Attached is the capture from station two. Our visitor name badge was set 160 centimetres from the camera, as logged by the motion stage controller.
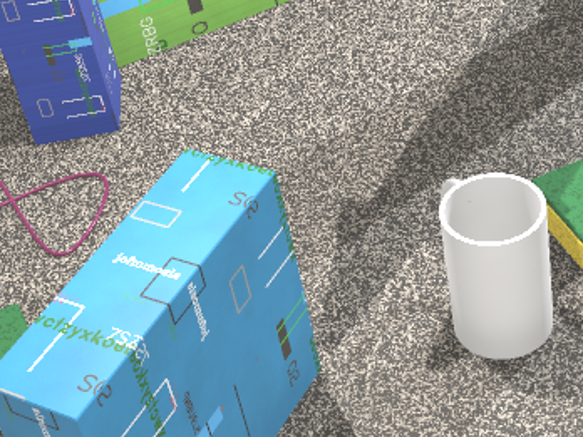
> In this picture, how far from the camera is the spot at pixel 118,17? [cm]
117.8 centimetres.
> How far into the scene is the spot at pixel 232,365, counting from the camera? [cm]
80.9 centimetres.
